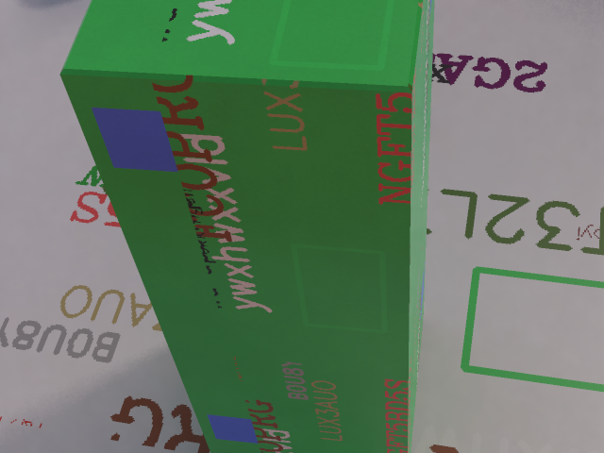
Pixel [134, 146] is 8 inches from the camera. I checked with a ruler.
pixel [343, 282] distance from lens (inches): 9
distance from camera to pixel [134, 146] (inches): 8
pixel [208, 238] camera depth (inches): 9
